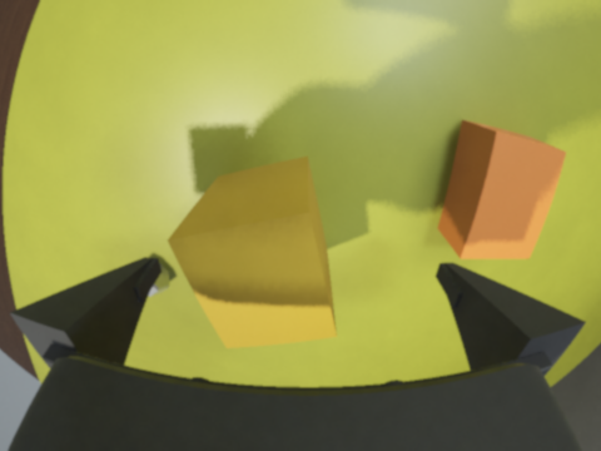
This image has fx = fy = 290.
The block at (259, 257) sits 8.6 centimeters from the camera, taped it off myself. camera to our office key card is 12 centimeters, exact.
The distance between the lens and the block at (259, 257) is 8.6 centimeters.
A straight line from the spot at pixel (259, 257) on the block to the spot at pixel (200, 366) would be 19 centimeters long.
